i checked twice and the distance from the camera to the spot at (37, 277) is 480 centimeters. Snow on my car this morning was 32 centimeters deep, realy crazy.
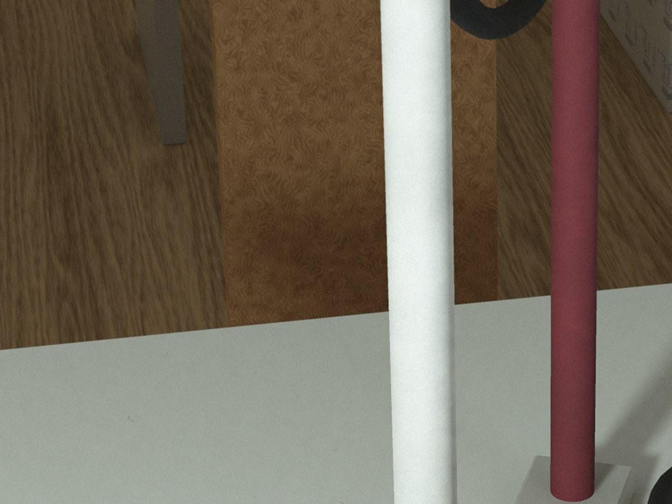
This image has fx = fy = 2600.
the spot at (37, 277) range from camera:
480 centimeters.
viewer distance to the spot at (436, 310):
132 centimeters.
